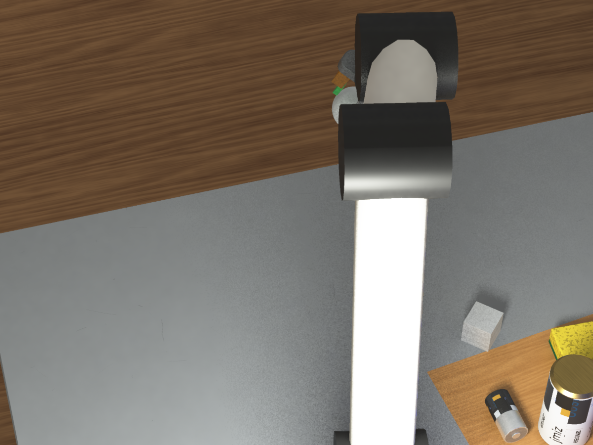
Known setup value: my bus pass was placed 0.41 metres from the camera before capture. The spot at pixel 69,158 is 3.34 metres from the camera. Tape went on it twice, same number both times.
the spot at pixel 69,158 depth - 3.34 metres
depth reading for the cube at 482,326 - 2.18 metres
